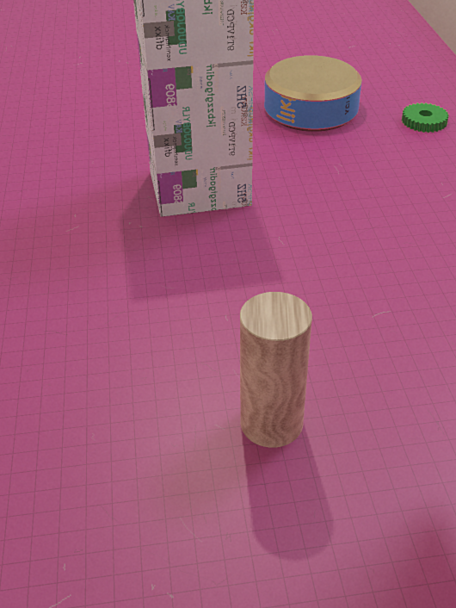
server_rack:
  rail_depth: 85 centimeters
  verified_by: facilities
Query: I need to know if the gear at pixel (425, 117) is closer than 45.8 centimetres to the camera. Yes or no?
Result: No.
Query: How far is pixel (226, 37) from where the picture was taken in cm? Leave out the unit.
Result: 47.1
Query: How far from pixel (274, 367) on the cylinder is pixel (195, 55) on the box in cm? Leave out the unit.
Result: 22.9
